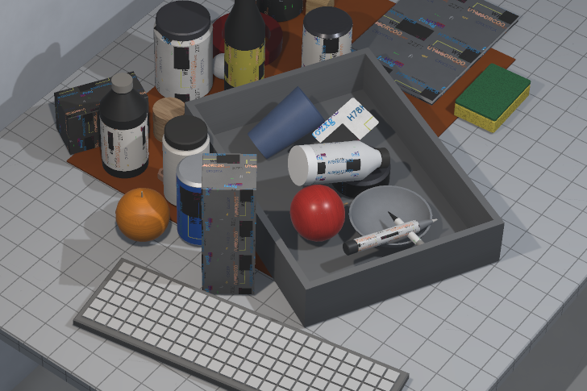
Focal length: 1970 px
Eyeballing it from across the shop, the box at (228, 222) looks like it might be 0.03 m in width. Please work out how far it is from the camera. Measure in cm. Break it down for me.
Real size ≈ 7.0 cm
Opposite edges: (202, 223), (255, 224)
Apparent size = sqrt((255 - 202)^2 + (224 - 223)^2) = 53 px
Depth = focal length * real size / apparent size = 1970 * 7.0 / 53 = 260.2 cm
